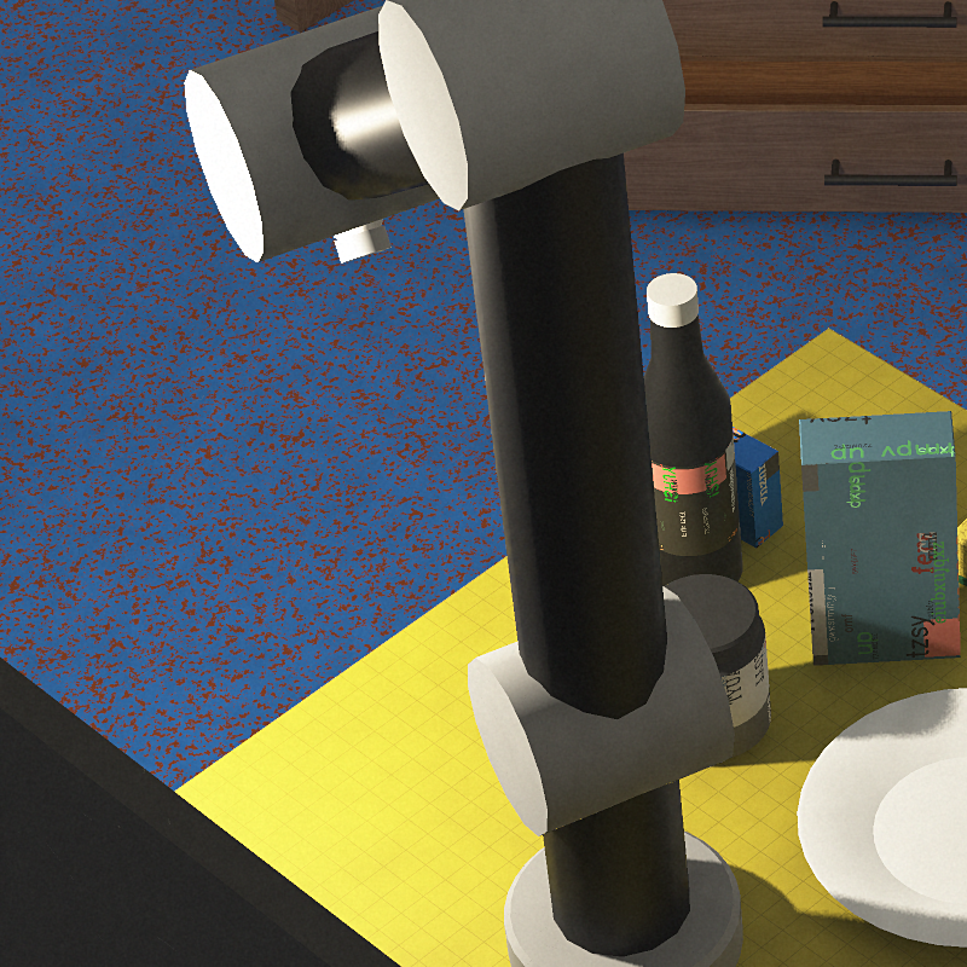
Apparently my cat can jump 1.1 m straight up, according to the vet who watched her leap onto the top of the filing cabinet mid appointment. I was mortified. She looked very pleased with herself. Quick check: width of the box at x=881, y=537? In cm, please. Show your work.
Distance from the camera ~ 247.0 cm
Edge pixels: (807, 542), (956, 534)
Size in the image = sqrt((956 - 807)**2 + (542 - 534)**2) = 149 px
Focal length ~ 4130 px
Real size = distance from the camera * size in the image / focal length = 247.0 * 149 / 4130 = 8.9 cm
